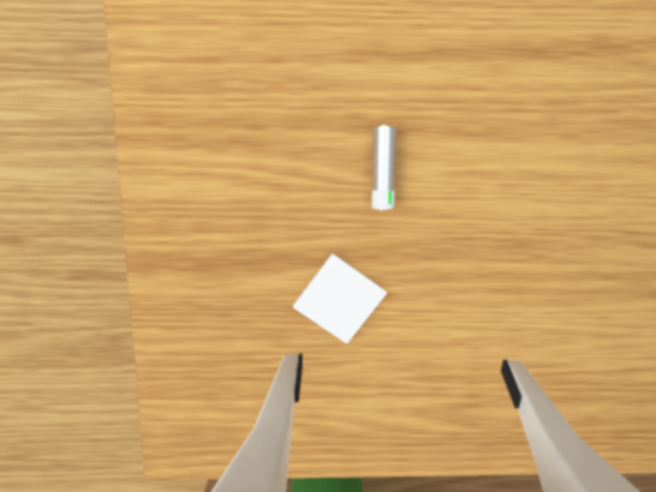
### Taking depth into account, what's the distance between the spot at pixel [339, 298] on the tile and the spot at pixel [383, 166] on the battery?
About 11.9 cm.

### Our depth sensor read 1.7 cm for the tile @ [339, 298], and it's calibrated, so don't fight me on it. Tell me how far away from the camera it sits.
I think there's been a mix-up: it looks like 45.6 cm, not 1.7 cm.

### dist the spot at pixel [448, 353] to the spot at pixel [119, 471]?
About 113.8 cm.

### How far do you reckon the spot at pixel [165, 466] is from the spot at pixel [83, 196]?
About 81.7 cm.

